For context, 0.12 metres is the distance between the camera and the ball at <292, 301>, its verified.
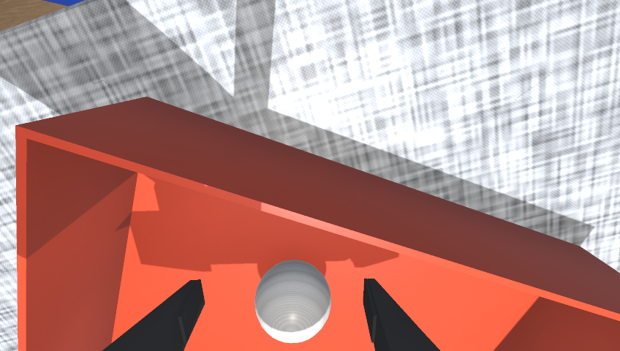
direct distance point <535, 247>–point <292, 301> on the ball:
0.107 metres
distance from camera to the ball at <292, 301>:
0.12 metres
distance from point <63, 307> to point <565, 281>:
0.183 metres
